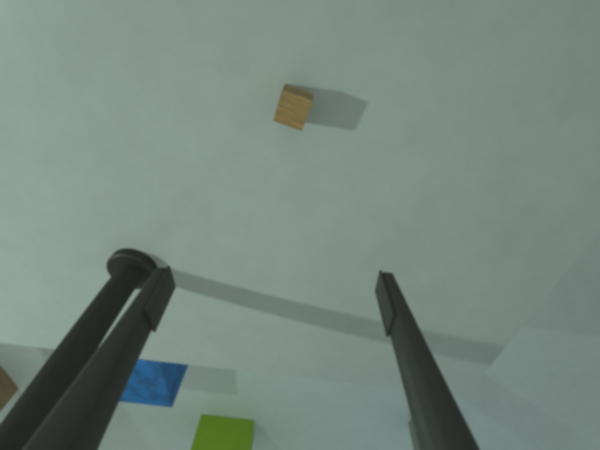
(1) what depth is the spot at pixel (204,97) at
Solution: about 41.8 cm
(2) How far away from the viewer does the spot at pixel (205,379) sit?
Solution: about 241 cm
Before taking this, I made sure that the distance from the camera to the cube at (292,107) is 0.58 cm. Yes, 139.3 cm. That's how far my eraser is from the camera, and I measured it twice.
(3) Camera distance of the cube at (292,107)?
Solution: Roughly 38.1 cm. The 0.58 cm figure must have the wrong number or unit.
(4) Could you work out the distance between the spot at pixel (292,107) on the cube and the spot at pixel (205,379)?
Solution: about 253 cm
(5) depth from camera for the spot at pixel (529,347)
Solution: about 196.4 cm
